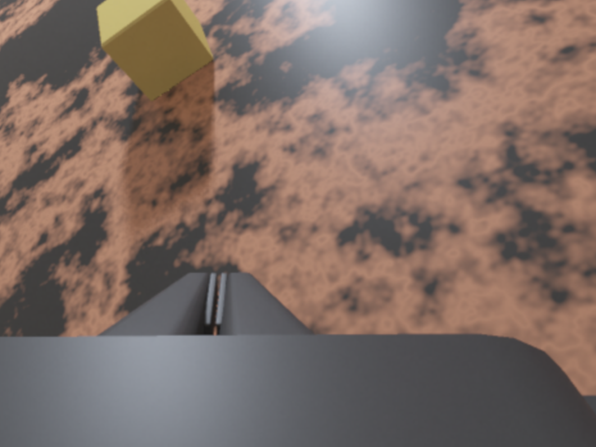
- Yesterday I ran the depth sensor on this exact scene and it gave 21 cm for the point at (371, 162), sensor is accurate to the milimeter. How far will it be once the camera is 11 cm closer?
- 10 cm.
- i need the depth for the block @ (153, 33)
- Approx. 27.2 cm.
